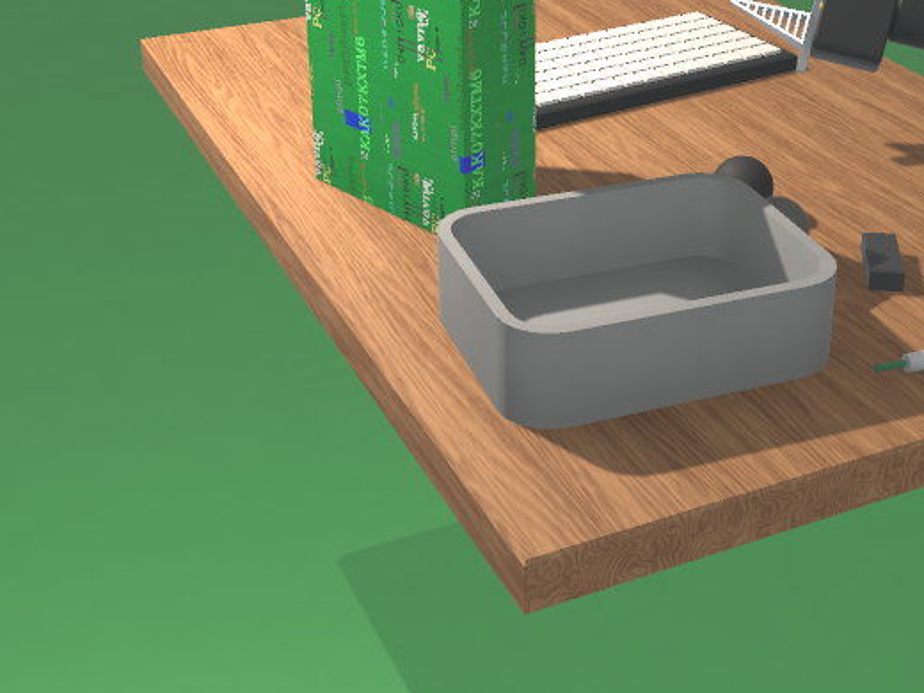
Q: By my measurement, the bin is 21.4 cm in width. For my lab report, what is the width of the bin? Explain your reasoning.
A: Real size ≈ 21.4 cm (given)
Answer: 21.4 cm
